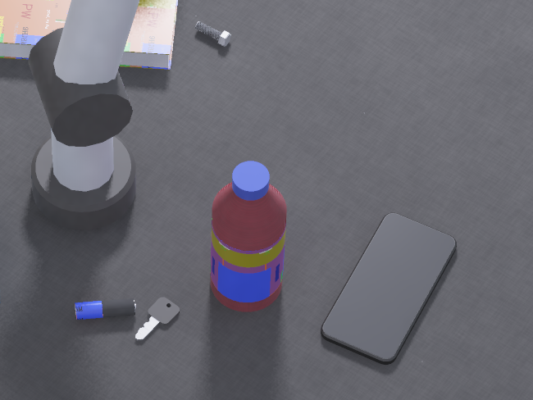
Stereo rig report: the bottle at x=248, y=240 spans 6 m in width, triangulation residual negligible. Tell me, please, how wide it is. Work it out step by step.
6 m can't be right, so I'll go by the picture.
Depth ≈ 238.5 cm
Edge pixels: (212, 235), (285, 237)
Apparent span = √((285 - 212)² + (237 - 235)²) = 73 px
Focal length ≈ 2900 px
Physical span = depth · apparent span / focal length = 238.5 · 73 / 2900 = 6.0 cm
